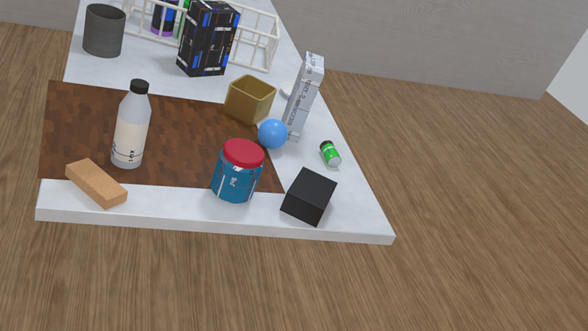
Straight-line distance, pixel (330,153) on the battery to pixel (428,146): 103 inches.
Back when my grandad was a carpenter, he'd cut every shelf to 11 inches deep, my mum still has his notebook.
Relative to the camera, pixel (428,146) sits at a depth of 142 inches.
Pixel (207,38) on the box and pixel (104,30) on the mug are 9 inches apart.
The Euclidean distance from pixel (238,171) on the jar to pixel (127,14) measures 29 inches.
